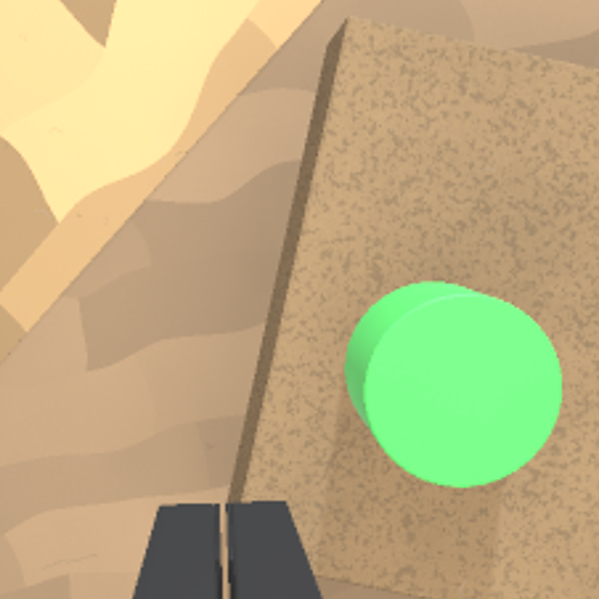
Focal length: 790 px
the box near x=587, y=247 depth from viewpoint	0.179 m
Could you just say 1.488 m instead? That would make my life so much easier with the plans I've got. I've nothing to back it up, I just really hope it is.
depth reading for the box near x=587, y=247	0.179 m
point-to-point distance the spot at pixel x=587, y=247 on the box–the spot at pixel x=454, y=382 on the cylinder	0.049 m
